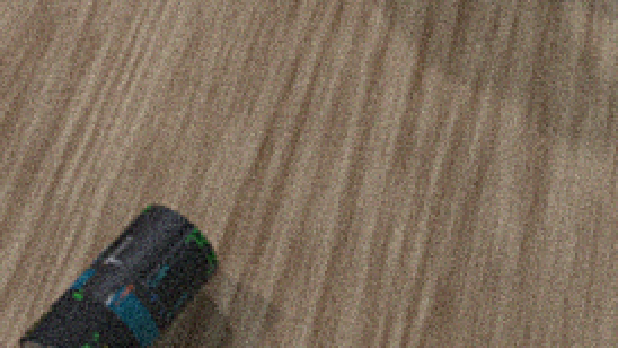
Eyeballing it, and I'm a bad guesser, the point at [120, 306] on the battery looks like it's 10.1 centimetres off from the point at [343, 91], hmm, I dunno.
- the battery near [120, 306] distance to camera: 25.8 centimetres
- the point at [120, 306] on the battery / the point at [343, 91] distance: 11.5 centimetres
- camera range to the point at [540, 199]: 33.3 centimetres
